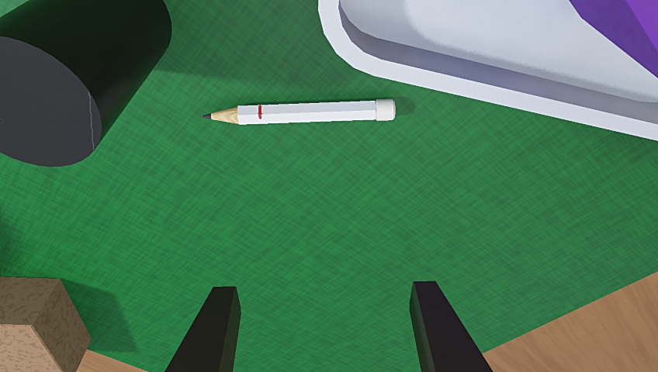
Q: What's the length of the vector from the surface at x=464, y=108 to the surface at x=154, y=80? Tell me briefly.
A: Roughly 5.8 inches in a straight line.
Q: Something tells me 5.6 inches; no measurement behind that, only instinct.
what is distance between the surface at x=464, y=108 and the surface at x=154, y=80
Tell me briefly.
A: About 5.8 inches.
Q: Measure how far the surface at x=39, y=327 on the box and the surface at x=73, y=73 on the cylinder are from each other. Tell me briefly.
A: Just about 8.9 inches.
